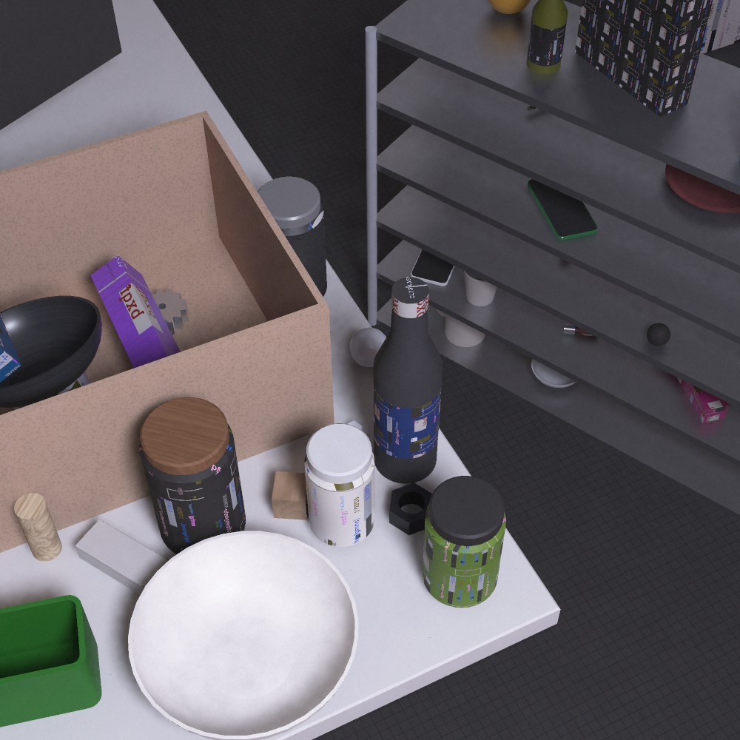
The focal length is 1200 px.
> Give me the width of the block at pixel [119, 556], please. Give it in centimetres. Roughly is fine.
Approximately 4 cm
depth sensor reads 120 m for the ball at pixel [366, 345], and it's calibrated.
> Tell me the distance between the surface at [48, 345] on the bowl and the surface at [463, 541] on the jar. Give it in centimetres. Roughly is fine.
Approximately 44 cm
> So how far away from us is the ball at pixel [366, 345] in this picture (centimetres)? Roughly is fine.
I think there's been a mix-up: it looks like 119 cm, not 120 m.
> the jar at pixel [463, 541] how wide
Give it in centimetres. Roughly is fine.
Approximately 6 cm
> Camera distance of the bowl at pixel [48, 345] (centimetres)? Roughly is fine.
Approximately 113 cm
